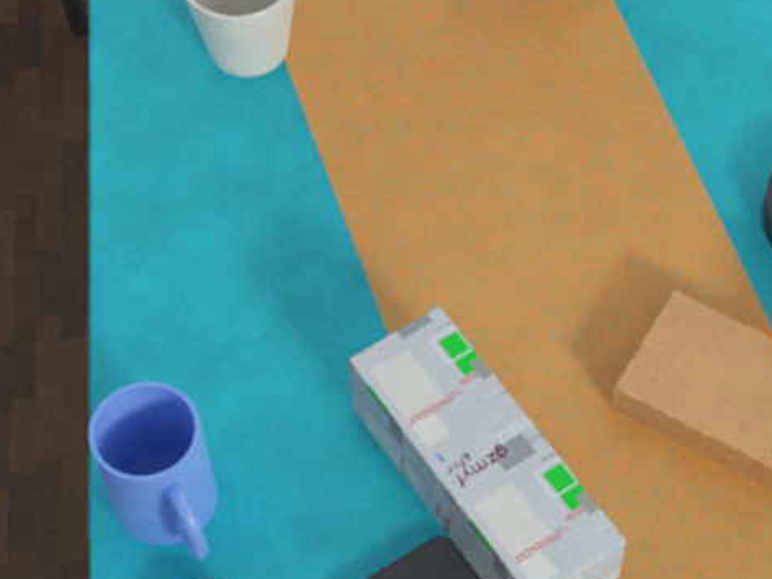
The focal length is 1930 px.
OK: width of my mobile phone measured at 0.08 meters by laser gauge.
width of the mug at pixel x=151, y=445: 0.06 meters
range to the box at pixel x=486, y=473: 1.21 meters
